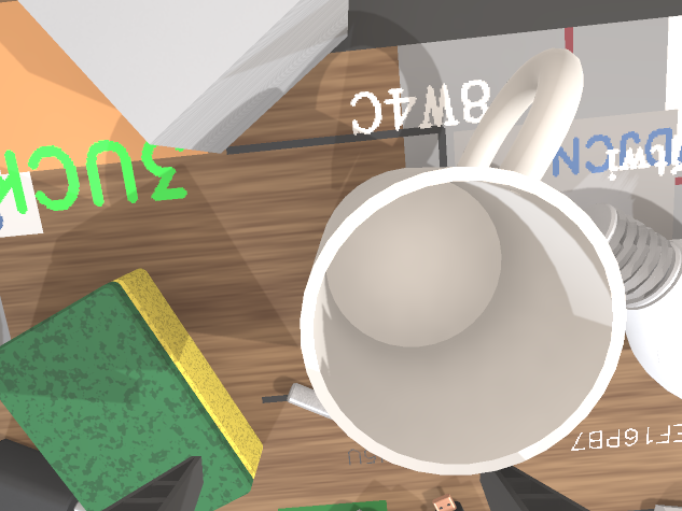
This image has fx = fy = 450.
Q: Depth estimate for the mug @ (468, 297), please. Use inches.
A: 6.8 inches
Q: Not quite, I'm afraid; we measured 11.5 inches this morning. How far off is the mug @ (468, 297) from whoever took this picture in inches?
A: 11.5 inches
